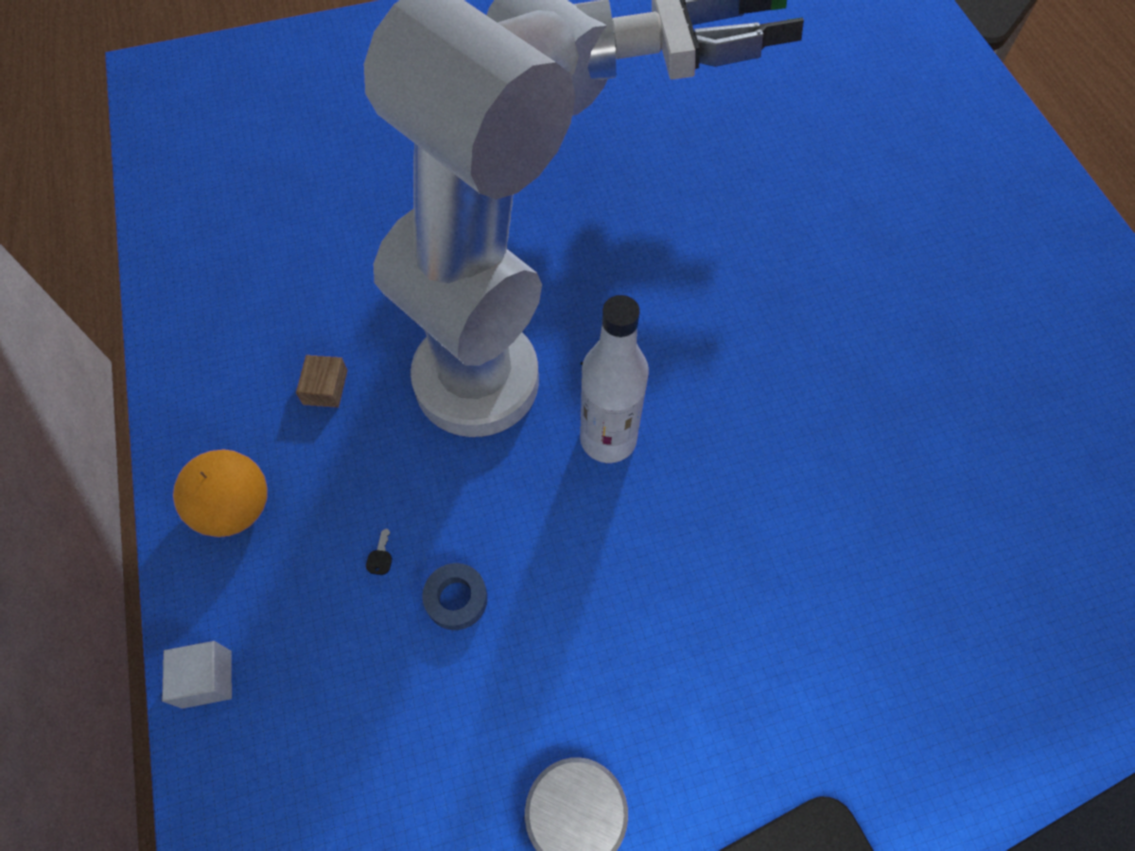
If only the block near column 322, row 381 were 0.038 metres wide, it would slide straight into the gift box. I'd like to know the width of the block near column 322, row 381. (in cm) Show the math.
Depth ≈ 87.4 cm
Endpoints: (300, 376), (343, 385)
Size in pixels = √((343 − 300)² + (385 − 376)²) = 44 px
Focal length ≈ 830 px
Real size = depth × size in pixels / focal length = 87.4 × 44 / 830 = 4.6 cm
